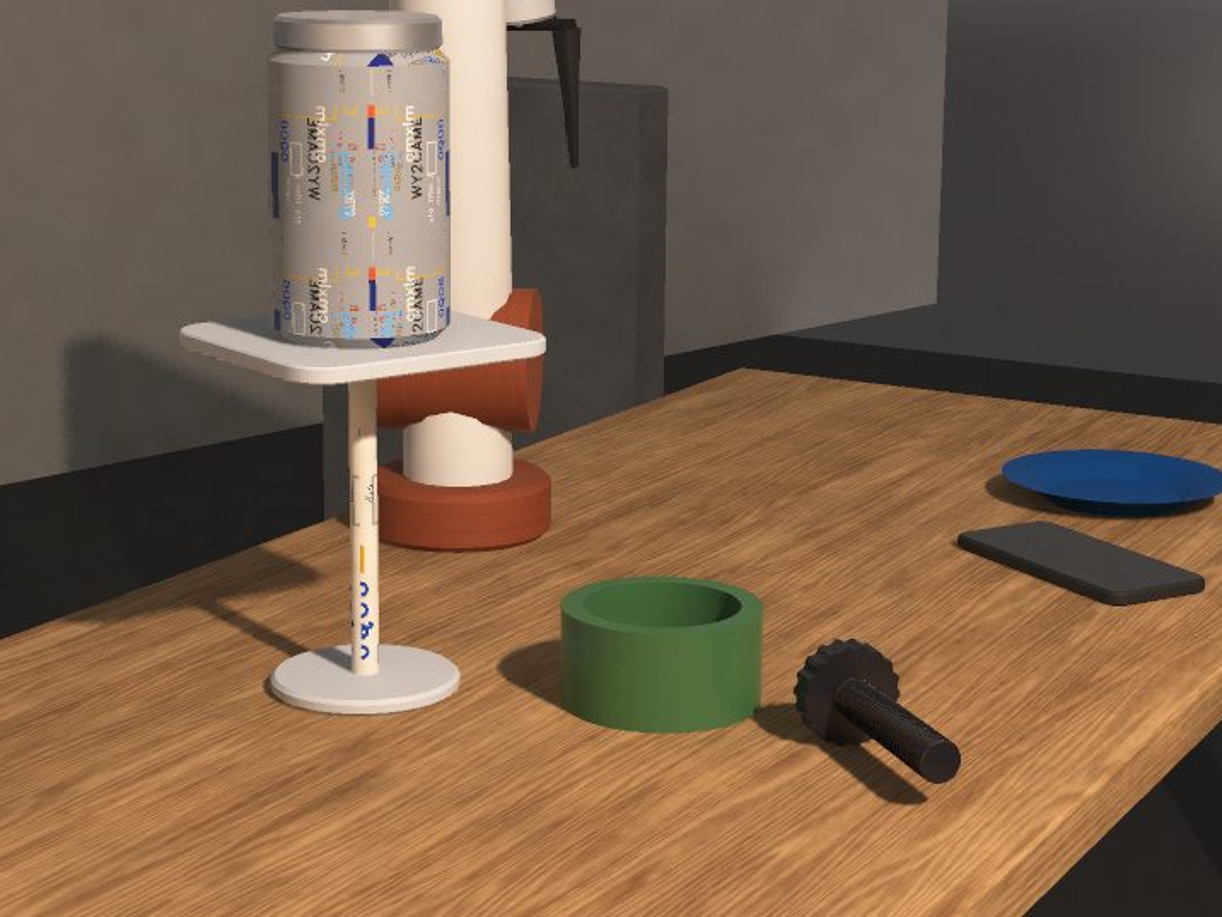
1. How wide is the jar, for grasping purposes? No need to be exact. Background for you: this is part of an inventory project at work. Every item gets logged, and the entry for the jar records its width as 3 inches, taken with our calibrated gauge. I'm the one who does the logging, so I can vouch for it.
Using the given value, 3 inches.
